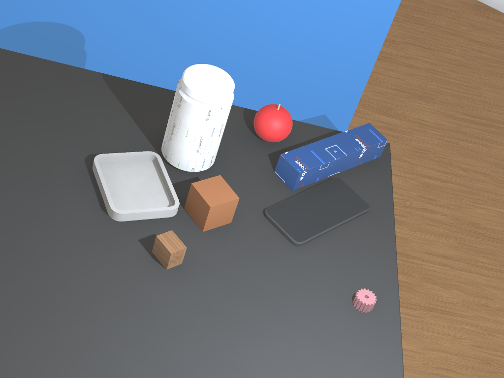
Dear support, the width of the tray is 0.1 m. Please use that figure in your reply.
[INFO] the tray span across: 0.1 m
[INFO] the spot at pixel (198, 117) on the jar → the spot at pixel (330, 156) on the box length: 0.2 m
